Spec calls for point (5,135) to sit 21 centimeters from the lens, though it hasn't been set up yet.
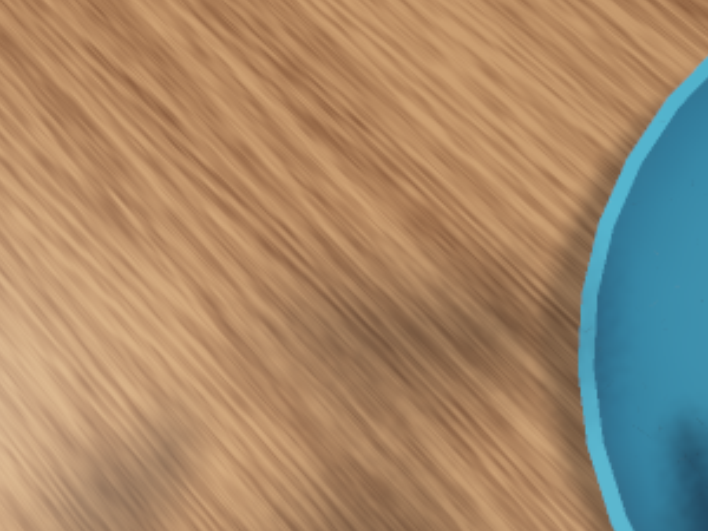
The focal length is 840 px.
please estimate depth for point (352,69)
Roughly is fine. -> 24 centimeters
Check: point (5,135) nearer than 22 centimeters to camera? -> no
